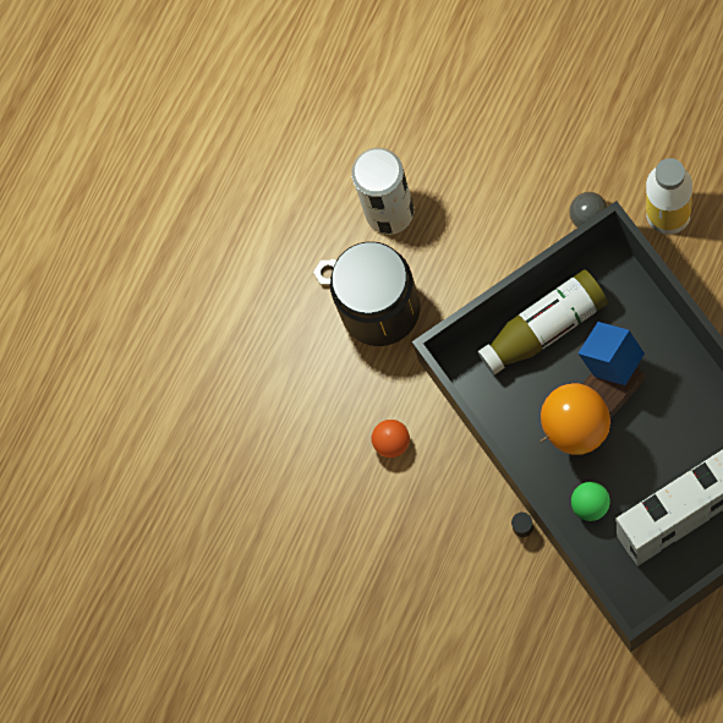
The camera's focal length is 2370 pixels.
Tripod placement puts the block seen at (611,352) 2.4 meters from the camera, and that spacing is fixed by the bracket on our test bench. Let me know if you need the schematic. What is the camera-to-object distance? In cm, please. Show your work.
Distance from the camera = 240.0 cm (given)
No estimate is needed, so the answer is 240.0 cm.
